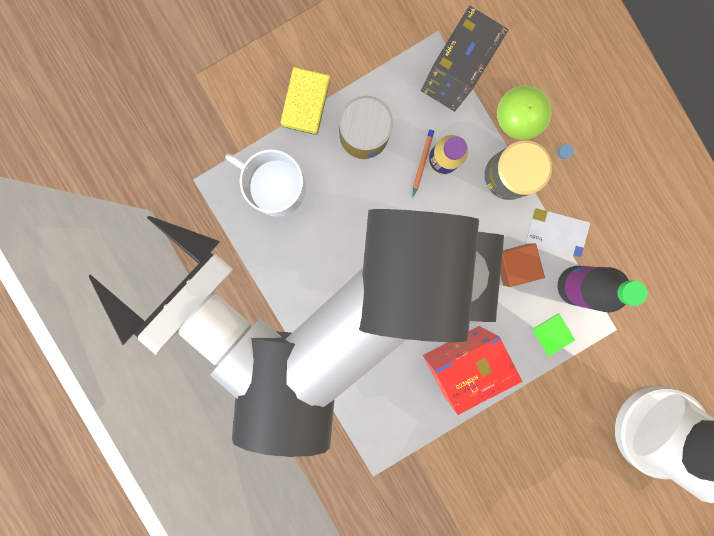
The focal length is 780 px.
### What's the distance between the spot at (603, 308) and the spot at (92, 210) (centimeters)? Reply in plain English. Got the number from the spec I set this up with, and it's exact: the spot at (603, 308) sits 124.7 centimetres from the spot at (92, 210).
124.7 centimetres

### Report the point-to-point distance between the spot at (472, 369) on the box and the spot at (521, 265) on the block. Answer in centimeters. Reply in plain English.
23.7 centimetres

